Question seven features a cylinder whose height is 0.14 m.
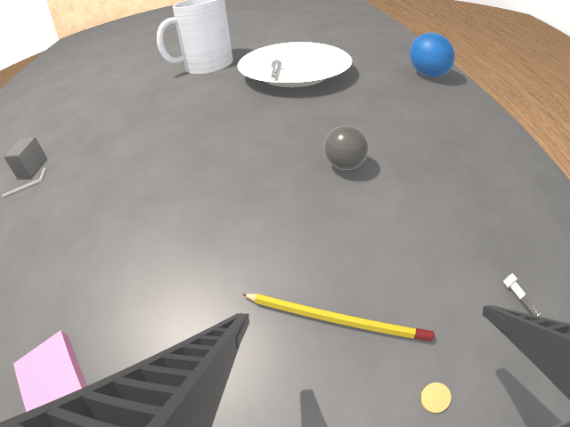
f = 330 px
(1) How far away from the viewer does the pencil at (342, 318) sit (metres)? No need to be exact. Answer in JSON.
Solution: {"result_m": 0.19}
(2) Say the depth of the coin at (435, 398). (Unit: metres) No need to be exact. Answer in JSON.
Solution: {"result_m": 0.15}
